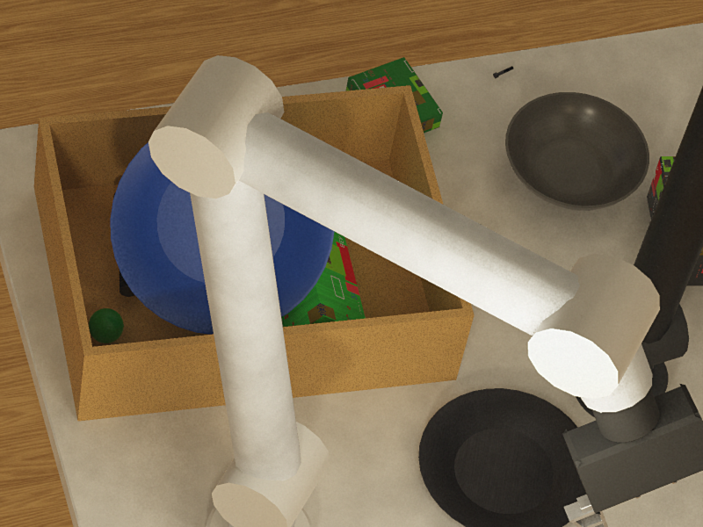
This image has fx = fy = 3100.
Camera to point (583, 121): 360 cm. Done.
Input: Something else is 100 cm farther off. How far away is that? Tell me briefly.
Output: Going by the figure you gave, it's 460 cm.
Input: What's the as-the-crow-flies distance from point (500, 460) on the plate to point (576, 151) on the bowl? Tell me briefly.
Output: It comes to 44 cm.
